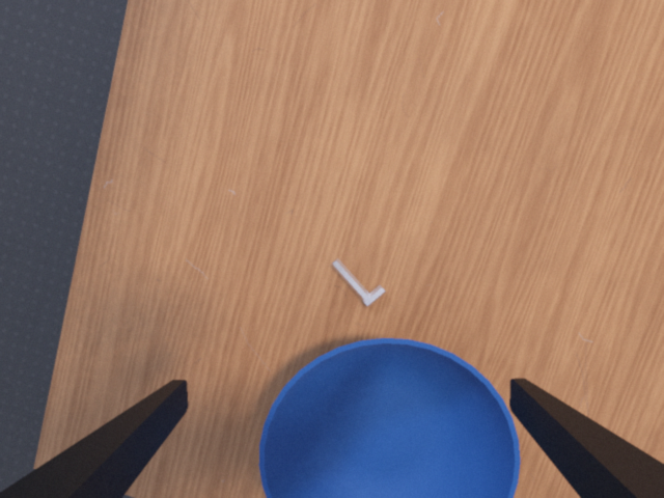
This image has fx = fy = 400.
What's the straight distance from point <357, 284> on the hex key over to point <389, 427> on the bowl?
98mm

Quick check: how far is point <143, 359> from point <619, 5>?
361mm

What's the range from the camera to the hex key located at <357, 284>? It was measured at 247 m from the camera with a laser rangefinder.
About 247mm, going by the photo. Is 247 m a typo?

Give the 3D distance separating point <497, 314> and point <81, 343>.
272mm

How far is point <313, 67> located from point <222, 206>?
101mm

